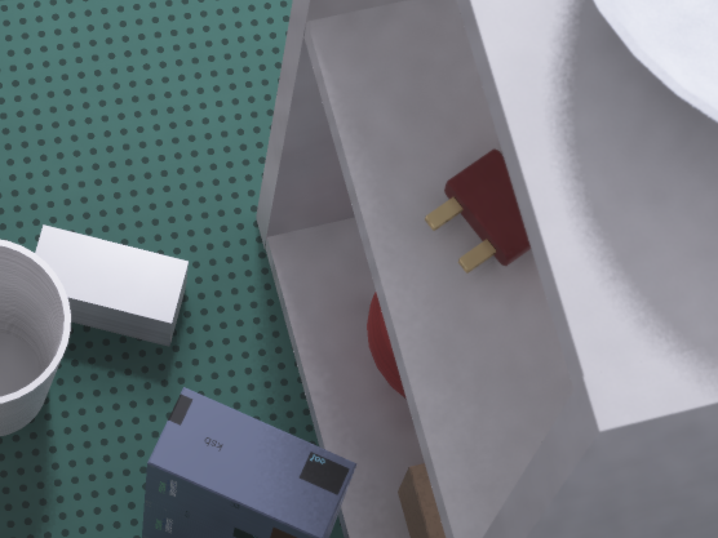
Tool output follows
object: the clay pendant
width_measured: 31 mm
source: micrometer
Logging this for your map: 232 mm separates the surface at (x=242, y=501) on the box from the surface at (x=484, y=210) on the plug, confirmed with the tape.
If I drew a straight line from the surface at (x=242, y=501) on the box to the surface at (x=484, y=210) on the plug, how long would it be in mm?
232 mm.

